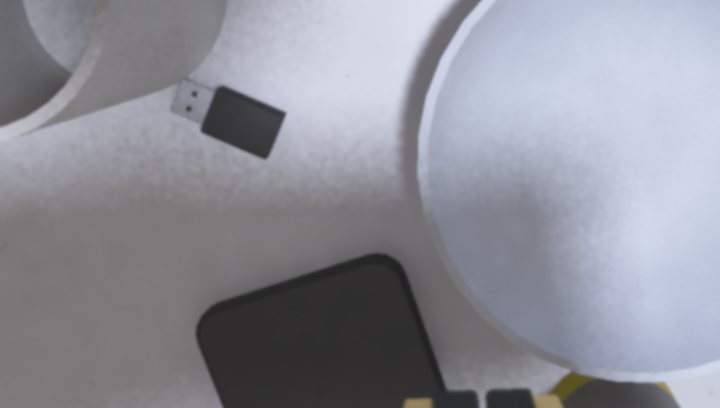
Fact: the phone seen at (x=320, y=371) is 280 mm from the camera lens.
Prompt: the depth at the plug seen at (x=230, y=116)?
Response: About 265 mm

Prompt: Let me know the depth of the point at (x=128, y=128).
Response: About 276 mm

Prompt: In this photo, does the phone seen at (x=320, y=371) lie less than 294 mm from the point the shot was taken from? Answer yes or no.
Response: Yes

